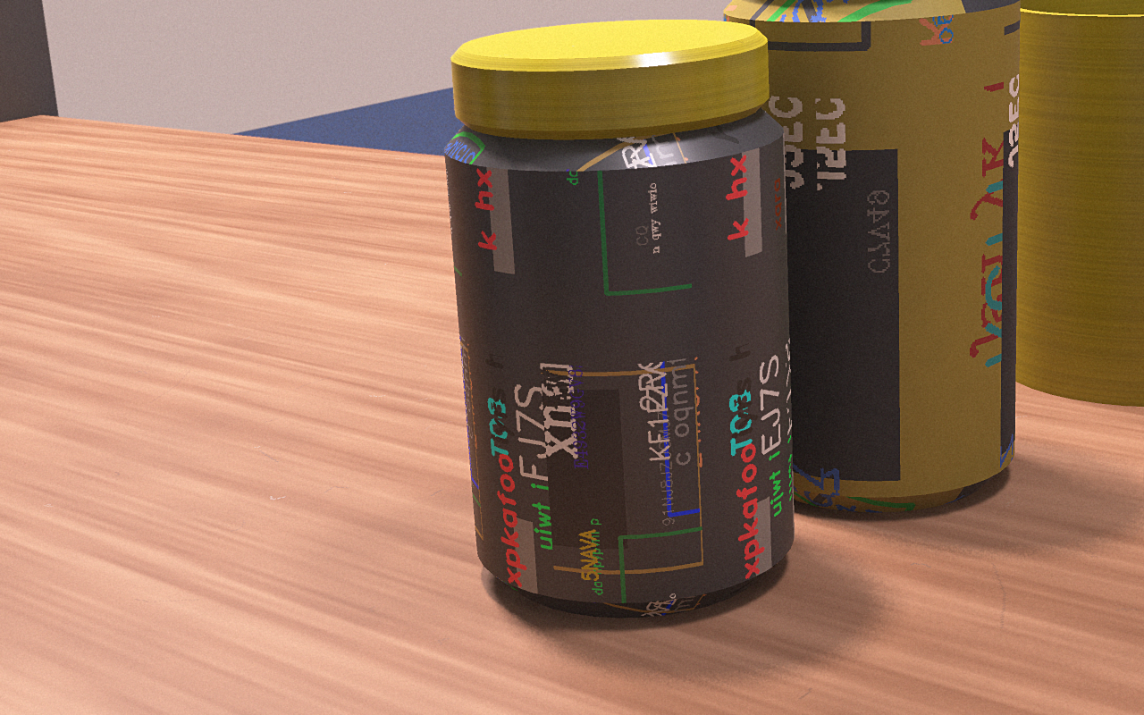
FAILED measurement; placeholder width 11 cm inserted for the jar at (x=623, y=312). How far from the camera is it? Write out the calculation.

Physical span ≈ 6.6 cm
Edge pixels: (459, 331), (788, 307)
Span in the image = √((788 - 459)² + (331 - 307)²) = 330 px
Focal length ≈ 1790 px
Distance from the camera = focal length · physical span / span in the image = 1790 · 6.6 / 330 = 35.8 cm
